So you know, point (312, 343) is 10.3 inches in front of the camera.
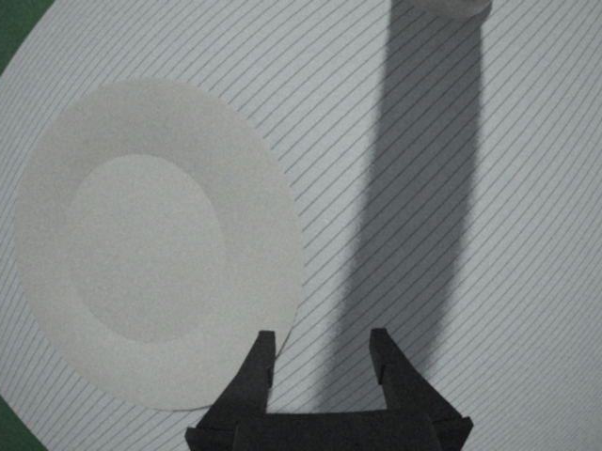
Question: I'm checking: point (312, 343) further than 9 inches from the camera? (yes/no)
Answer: yes

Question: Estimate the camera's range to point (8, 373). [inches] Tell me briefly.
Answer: Depth: 11.3 inches.

